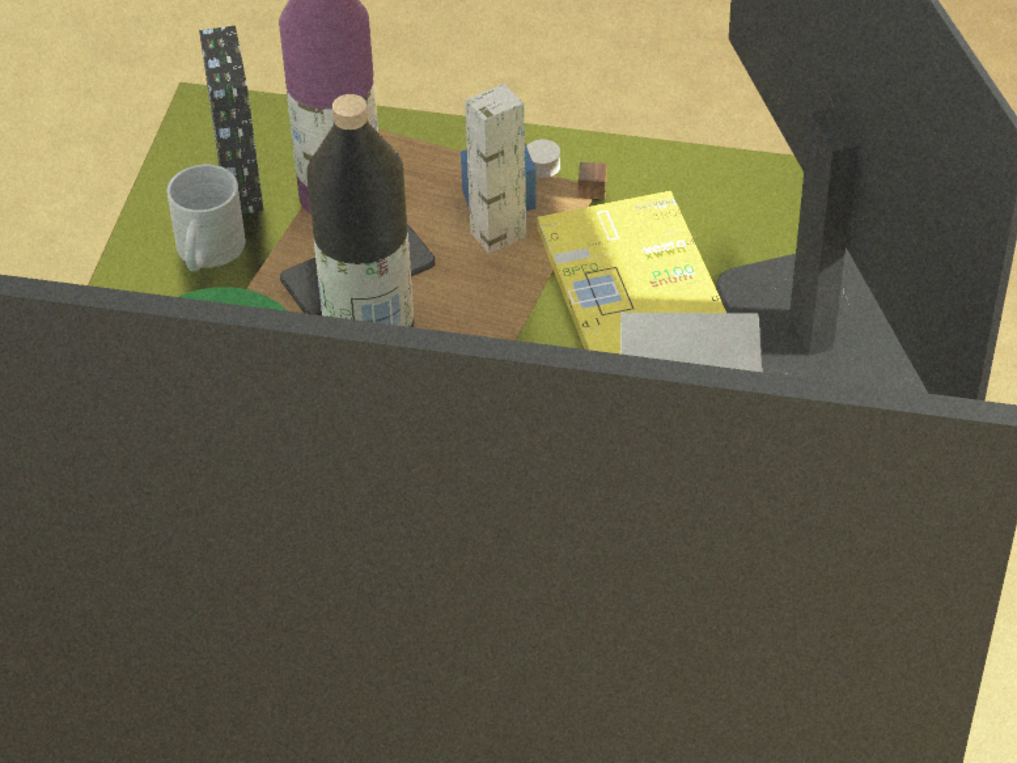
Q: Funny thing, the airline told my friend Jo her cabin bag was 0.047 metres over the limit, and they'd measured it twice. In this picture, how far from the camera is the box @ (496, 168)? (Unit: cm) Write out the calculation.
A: True size ≈ 5.6 cm
Opposite edges: (467, 170), (524, 167)
Size in pixels = √((524 − 467)² + (170 − 167)²) = 57 px
Focal length ≈ 2270 px
Distance from the camera = focal length × true size ÷ size in pixels = 2270 × 5.6 ÷ 57 = 223.0 cm
